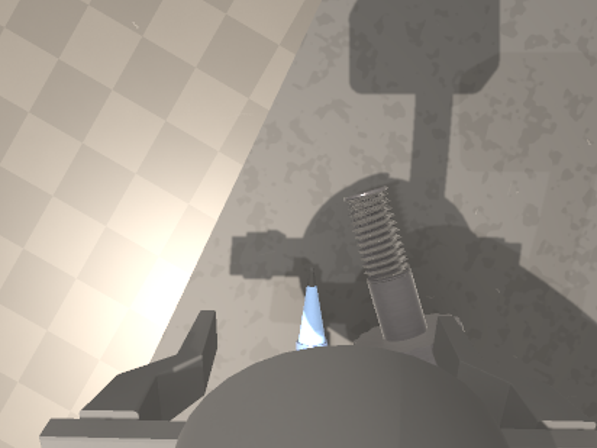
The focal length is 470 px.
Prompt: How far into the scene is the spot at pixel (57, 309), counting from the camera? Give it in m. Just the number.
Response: 0.225

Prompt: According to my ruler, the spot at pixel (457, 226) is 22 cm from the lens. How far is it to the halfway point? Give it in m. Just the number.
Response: 0.11

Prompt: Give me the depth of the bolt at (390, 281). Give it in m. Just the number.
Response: 0.187

